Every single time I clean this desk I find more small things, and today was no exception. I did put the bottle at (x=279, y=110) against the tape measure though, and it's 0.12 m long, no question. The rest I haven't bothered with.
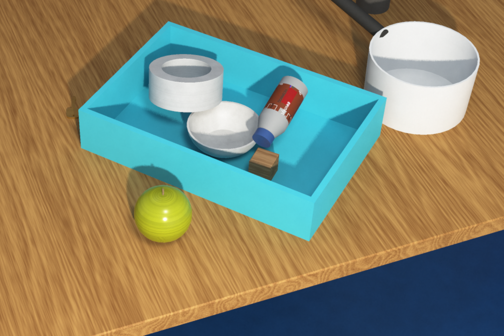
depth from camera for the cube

1.6 m

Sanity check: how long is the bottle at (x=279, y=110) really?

0.12 m

